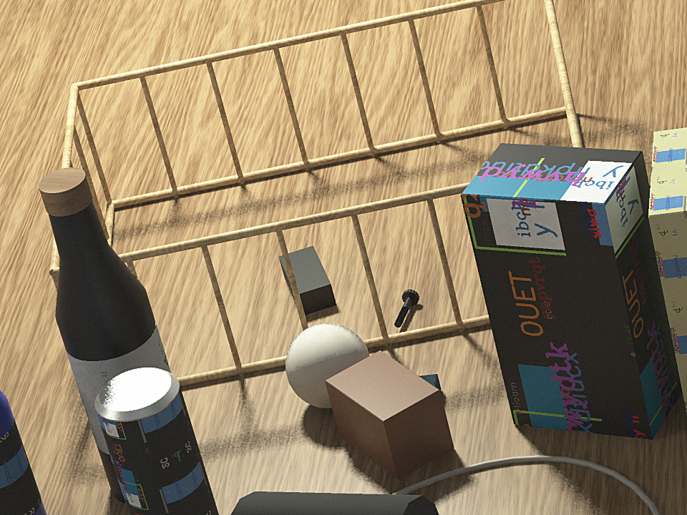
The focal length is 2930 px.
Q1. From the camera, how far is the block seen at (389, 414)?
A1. Around 185 centimetres

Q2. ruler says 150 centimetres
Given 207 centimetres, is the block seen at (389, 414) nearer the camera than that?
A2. Yes

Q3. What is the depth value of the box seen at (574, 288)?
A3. Around 146 centimetres

